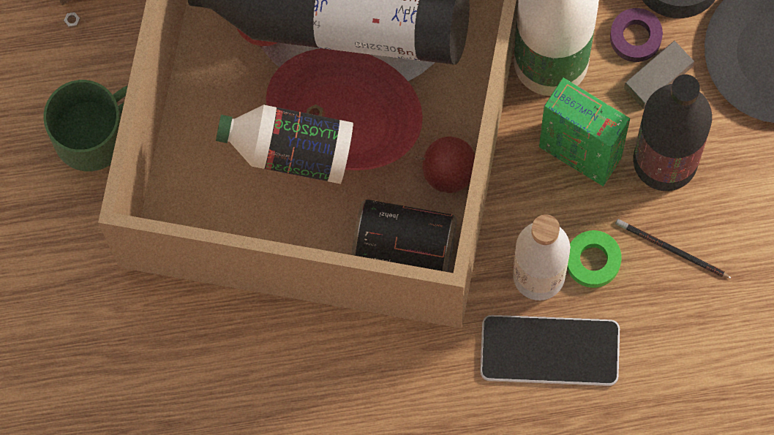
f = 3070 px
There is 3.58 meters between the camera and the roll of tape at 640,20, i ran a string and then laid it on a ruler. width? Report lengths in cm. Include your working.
Depth: about 358.0 cm (your figure)
Edges: (610, 35), (662, 35)
Size in the image = 662 - 610 = 52 px
True size = depth * size in the image / focal length = 358.0 * 52 / 3070 = 6.1 cm
